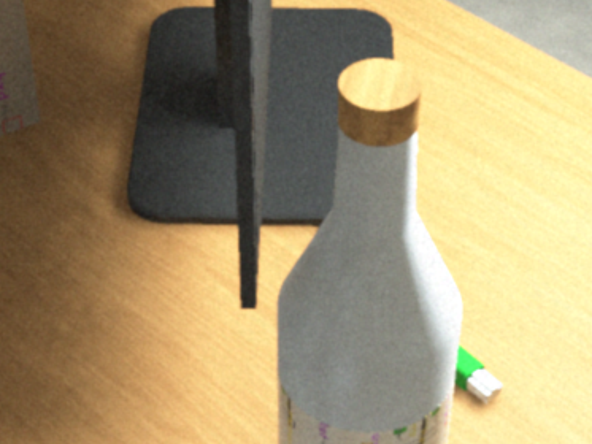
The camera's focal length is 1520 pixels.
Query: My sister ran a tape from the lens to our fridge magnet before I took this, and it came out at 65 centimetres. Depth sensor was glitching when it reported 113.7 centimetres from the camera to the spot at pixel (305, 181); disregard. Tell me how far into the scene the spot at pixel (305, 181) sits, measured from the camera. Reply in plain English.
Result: Along the camera's viewing axis, the spot at pixel (305, 181) is 94.9 centimetres out.
